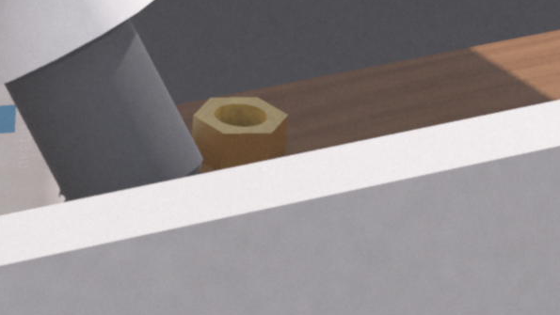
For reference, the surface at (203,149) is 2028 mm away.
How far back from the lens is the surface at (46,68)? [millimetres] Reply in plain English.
Seen from the camera, the surface at (46,68) lies at a depth of 1374 mm.
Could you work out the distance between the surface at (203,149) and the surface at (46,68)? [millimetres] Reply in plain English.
The vector from the surface at (203,149) to the surface at (46,68) has a length of 656 mm.
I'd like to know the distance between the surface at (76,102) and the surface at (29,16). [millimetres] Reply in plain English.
Going straight from the surface at (76,102) to the surface at (29,16) covers 41 mm.
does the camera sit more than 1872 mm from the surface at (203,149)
yes
